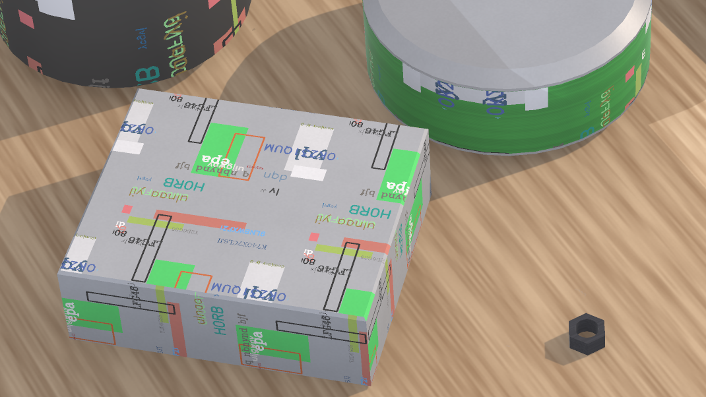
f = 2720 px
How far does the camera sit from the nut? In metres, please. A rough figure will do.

0.74

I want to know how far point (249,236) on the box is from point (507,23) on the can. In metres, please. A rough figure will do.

0.1

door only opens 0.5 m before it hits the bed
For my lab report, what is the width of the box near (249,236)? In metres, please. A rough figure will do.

0.09

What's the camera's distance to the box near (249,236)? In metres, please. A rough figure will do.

0.73

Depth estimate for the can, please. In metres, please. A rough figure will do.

0.78

